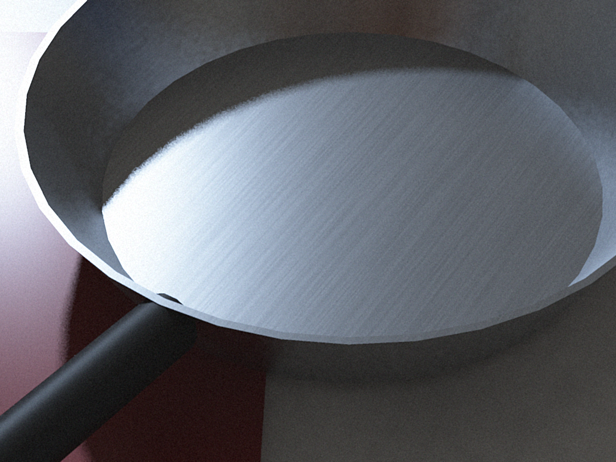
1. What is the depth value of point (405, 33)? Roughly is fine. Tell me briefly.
Roughly 74 cm from the viewpoint.
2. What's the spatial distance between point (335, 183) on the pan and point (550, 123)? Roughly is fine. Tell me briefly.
approx 9 cm
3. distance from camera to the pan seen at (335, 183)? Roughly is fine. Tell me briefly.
Maybe 67 cm.
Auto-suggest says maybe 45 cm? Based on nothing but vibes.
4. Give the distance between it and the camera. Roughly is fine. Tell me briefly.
Approximately 67 cm.
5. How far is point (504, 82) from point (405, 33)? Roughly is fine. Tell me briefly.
About 5 cm.
